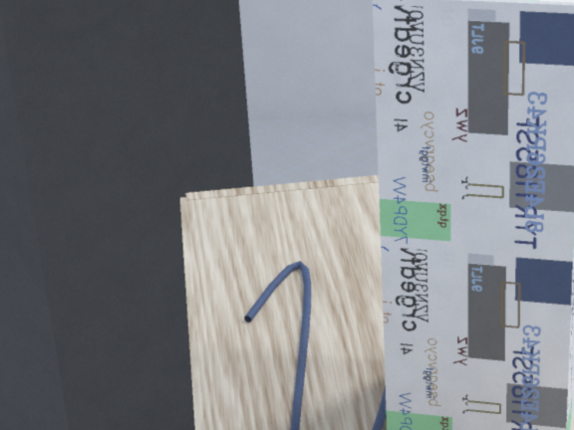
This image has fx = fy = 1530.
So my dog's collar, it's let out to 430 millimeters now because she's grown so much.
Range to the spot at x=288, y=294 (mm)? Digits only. 783
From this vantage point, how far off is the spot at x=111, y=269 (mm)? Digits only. 2560
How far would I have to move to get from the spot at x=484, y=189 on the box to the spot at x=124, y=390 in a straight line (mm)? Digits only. 2140
